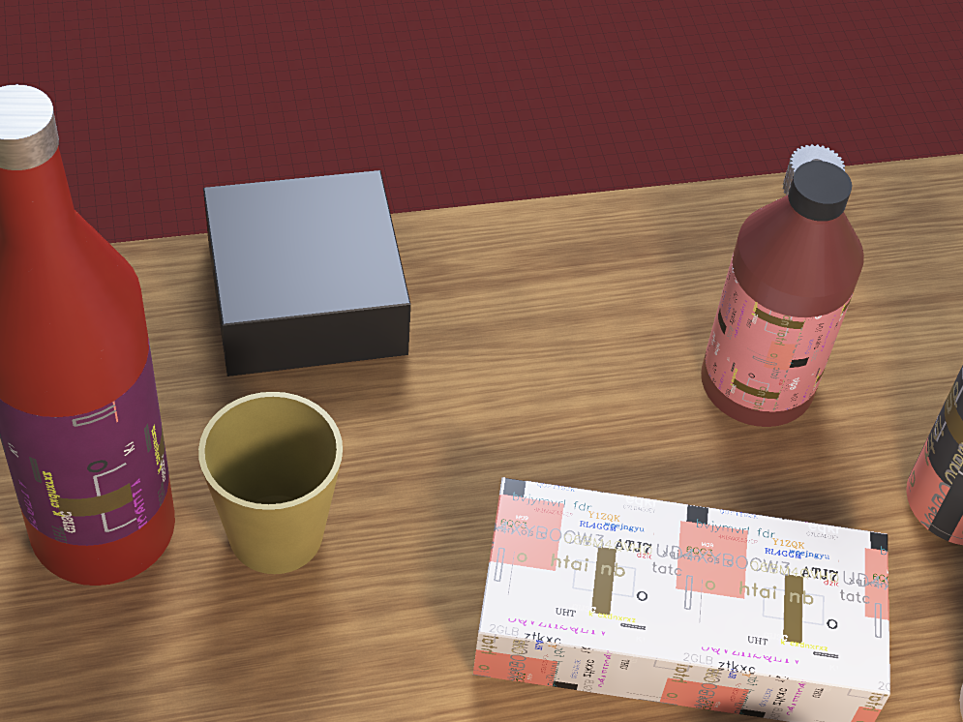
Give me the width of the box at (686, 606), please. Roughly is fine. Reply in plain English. I'd estimate 10 cm.
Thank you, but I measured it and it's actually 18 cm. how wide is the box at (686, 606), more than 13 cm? yep
